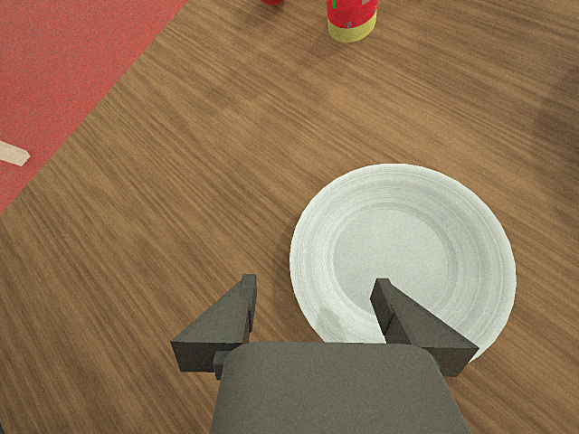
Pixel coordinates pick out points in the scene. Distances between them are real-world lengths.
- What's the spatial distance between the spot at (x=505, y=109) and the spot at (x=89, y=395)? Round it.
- 17 inches
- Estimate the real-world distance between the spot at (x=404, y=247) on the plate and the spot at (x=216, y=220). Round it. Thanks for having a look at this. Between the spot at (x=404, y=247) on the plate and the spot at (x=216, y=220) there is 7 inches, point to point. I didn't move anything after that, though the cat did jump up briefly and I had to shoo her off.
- 7 inches
